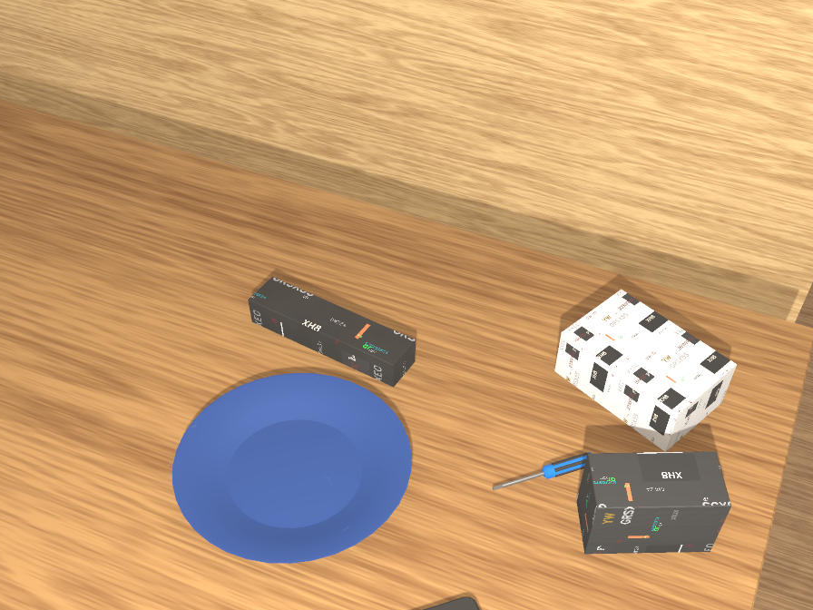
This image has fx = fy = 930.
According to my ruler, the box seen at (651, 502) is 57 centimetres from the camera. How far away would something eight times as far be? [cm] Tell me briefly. That would be 456 cm.
